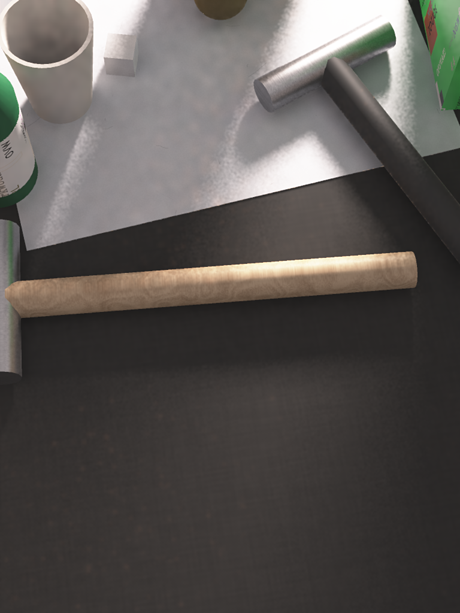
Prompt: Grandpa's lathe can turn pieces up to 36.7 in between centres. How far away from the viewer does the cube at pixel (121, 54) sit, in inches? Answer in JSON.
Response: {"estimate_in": 31}

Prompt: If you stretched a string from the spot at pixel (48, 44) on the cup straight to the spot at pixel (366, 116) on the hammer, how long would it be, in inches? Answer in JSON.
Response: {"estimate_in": 9.3}

